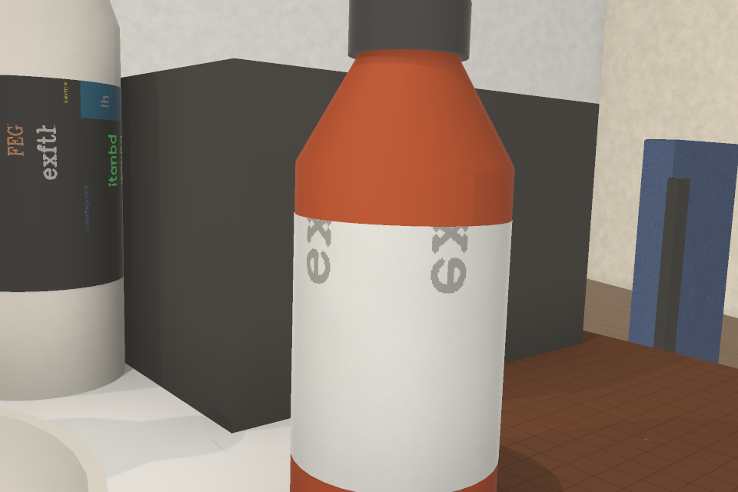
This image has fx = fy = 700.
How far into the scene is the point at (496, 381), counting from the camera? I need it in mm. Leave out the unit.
170
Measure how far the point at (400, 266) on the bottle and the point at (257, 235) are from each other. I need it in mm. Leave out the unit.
86
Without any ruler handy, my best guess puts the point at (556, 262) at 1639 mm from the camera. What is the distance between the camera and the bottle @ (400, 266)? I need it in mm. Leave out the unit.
152
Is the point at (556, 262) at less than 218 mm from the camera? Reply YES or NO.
NO.
